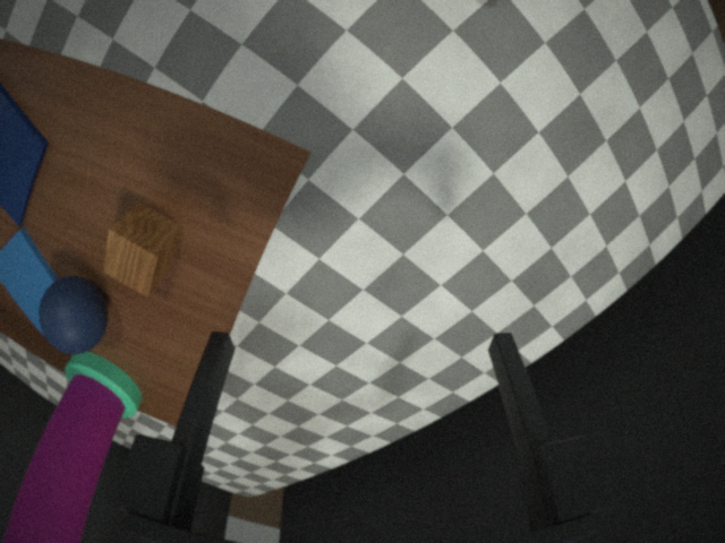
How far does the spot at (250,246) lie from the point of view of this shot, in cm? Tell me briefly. The camera is separated from the spot at (250,246) by 19 cm.
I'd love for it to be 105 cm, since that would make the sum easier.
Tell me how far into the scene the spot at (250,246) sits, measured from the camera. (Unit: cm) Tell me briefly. The distance between the lens and the spot at (250,246) is 19 cm.
